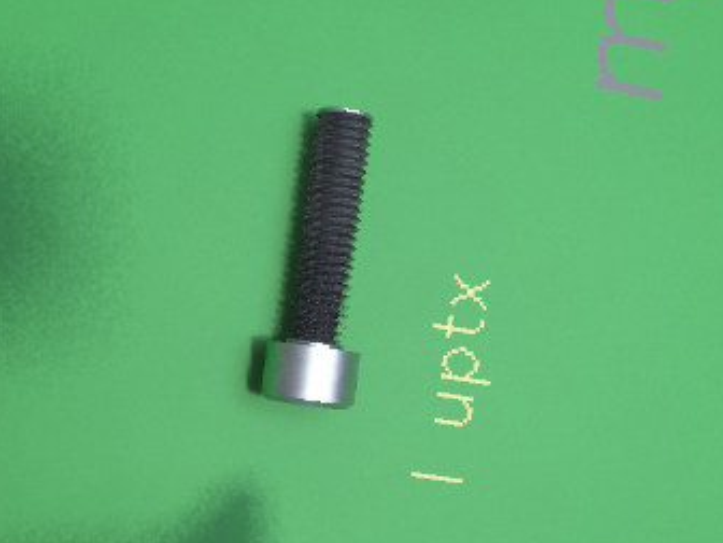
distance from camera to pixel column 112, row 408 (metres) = 0.159
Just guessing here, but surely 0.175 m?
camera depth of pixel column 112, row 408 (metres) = 0.159
